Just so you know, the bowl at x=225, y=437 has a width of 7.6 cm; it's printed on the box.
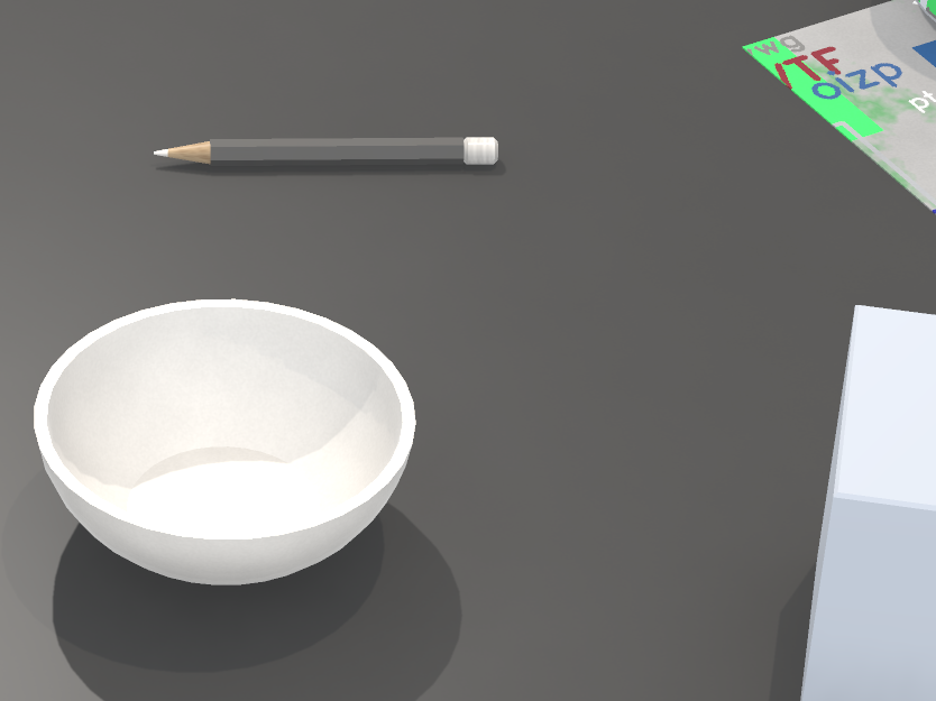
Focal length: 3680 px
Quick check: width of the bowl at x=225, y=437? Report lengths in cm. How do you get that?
True size = 7.6 cm (as stated)
There's nothing to calculate: the width is 7.6 cm.
